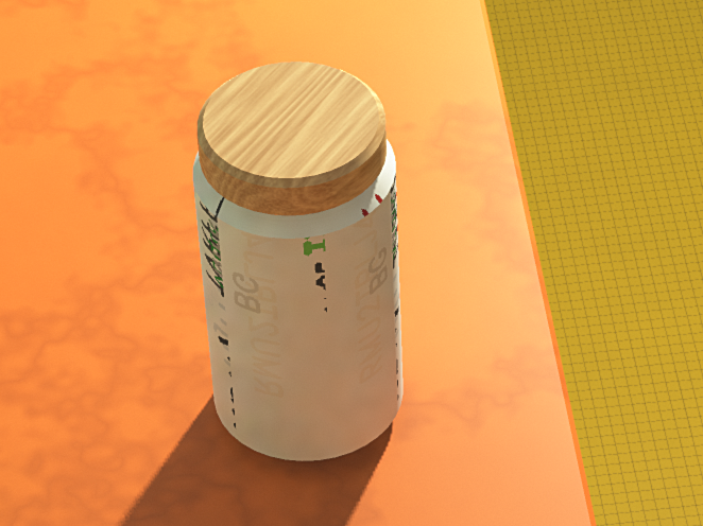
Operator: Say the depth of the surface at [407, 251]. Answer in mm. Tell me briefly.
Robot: The surface at [407, 251] is at a depth of 1052 millimetres.
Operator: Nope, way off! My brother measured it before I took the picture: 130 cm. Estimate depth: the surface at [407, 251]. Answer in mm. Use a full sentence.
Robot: The range from the camera to the surface at [407, 251] is 1300 millimetres.
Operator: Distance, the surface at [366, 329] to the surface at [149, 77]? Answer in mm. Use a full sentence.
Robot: The segment joining the surface at [366, 329] and the surface at [149, 77] has a length of 261 millimetres.
